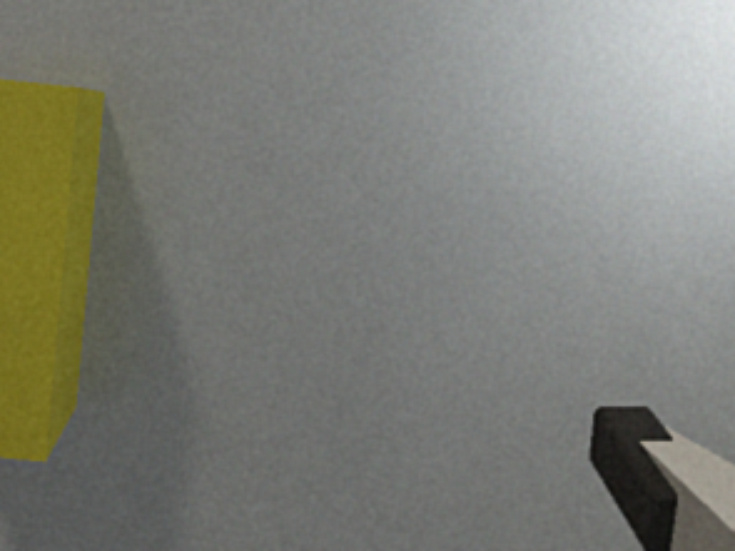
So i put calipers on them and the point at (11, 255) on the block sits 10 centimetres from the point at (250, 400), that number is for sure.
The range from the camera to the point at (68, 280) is 28 centimetres.
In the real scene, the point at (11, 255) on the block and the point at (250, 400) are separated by 10 centimetres, point to point.
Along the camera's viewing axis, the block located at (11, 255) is 26 centimetres out.
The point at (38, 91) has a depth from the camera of 26 centimetres.
